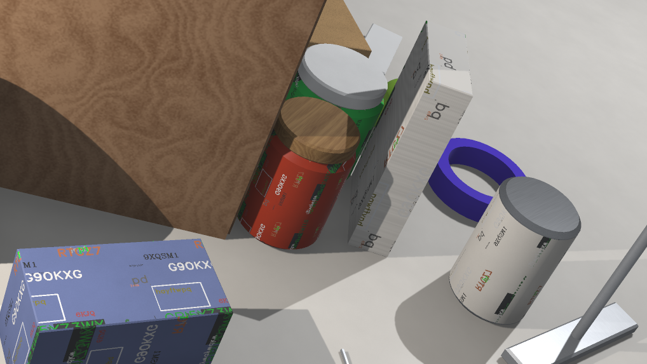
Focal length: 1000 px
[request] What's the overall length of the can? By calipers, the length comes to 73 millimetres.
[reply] 73 millimetres
